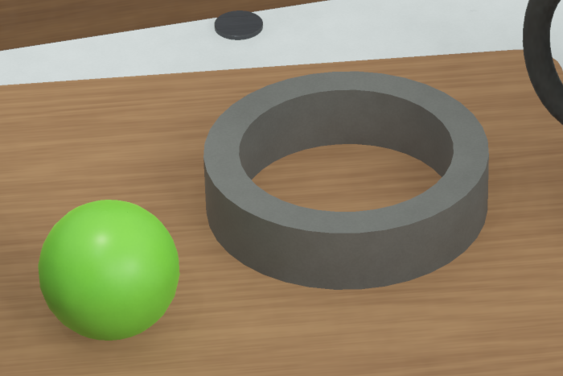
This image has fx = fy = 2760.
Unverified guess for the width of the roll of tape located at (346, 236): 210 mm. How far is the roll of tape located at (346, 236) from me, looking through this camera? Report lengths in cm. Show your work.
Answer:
True span ≈ 9.9 cm
Endpoints: (204, 180), (487, 180)
Span in the image = 487 − 204 = 283 px
Depth = focal length × true span ÷ span in the image = 2760 × 9.9 ÷ 283 = 96.6 cm
